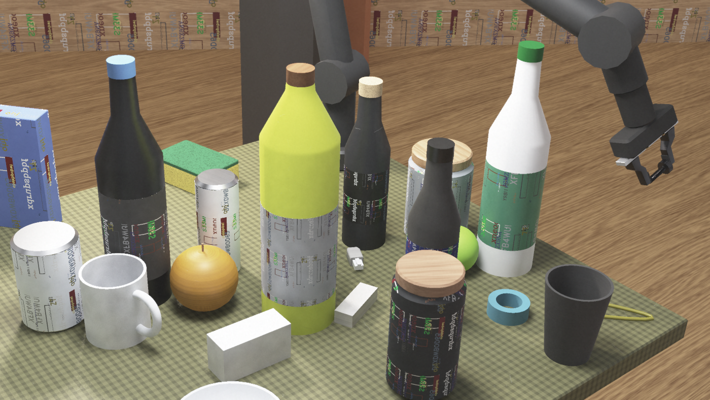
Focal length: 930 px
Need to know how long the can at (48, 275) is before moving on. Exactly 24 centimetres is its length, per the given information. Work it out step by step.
Real size ≈ 24.0 cm (given)
So the length is 24.0 cm.
